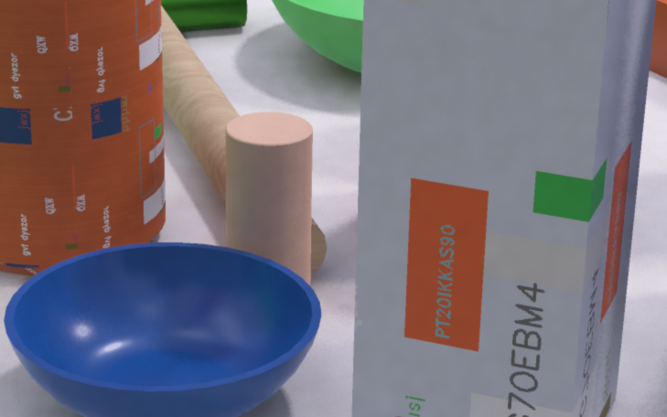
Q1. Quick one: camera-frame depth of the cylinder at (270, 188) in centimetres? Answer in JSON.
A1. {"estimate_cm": 61.7}

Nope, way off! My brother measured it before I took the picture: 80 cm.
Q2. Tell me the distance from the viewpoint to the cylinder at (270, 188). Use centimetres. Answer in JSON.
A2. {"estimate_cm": 80}

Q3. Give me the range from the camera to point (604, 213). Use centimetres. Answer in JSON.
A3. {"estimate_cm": 68}

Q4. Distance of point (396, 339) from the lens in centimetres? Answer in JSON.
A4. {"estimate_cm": 70.1}

